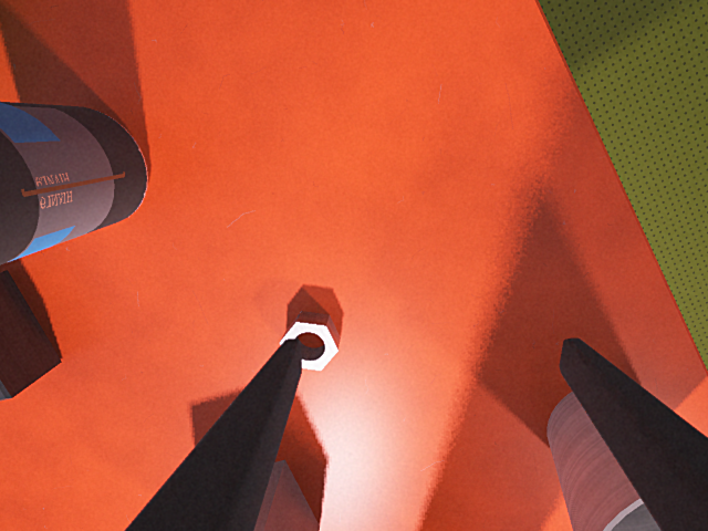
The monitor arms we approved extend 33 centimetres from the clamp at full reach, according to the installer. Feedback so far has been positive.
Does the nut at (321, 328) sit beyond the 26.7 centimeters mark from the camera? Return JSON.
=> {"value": false}
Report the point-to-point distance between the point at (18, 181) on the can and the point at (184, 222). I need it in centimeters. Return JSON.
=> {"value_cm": 8}
